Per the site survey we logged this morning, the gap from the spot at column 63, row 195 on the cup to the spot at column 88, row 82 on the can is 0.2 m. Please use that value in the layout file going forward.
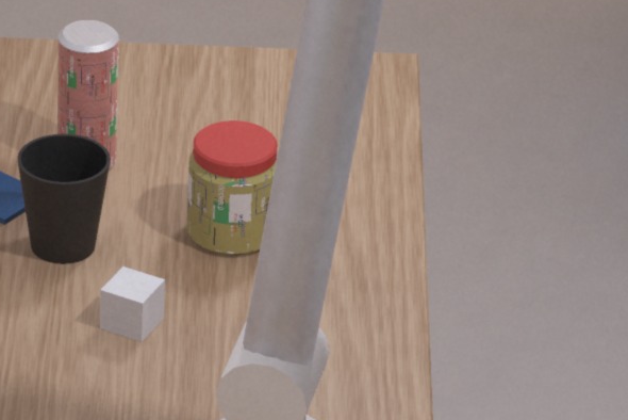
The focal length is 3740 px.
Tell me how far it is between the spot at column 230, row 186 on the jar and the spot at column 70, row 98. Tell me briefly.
0.25 m
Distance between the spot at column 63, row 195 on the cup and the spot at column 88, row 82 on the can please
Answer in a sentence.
I get 0.2 m.
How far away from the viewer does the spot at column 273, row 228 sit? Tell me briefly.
3.77 m from the camera.
